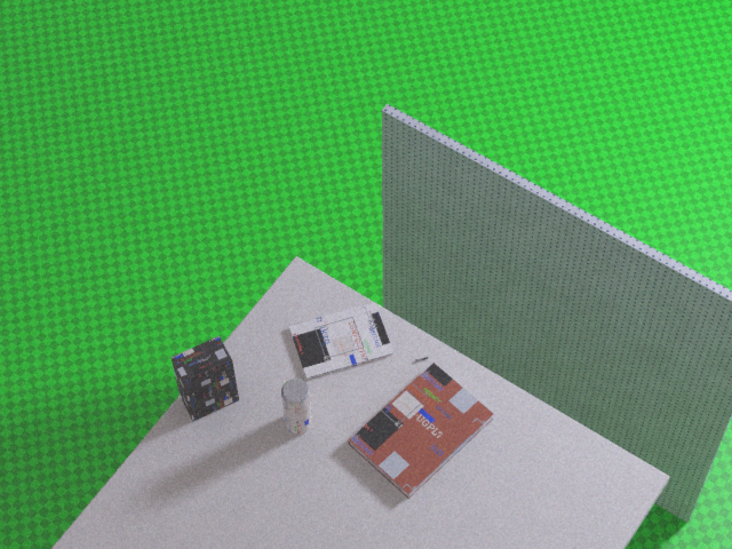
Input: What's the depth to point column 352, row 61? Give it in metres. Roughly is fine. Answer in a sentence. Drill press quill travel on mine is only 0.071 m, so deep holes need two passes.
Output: The camera sees point column 352, row 61 at a depth of 4.7 m.
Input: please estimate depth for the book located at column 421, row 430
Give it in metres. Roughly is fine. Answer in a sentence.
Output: The book located at column 421, row 430 is at a depth of 3.1 m.
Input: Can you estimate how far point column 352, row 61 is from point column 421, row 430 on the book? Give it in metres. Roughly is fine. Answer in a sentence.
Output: Taking depth into account, point column 421, row 430 on the book and point column 352, row 61 are 1.8 m apart.
